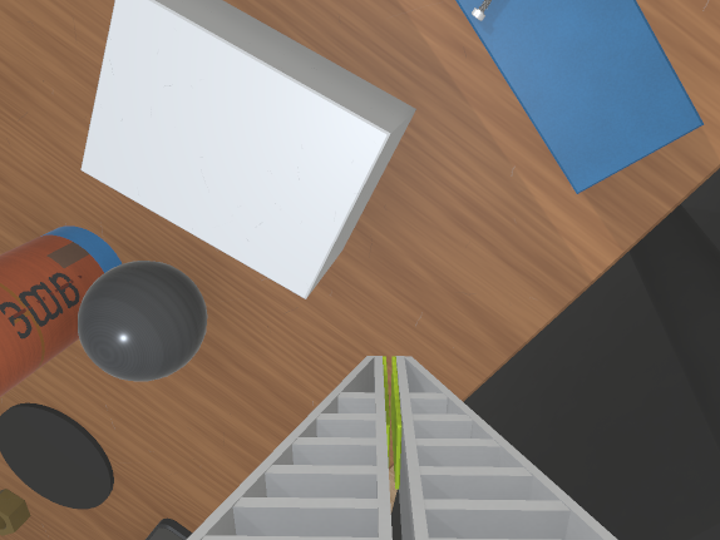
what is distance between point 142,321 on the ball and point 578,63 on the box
21.6 centimetres
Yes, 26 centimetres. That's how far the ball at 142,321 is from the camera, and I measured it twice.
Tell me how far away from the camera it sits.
26 centimetres
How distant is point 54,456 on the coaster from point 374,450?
42.6 centimetres
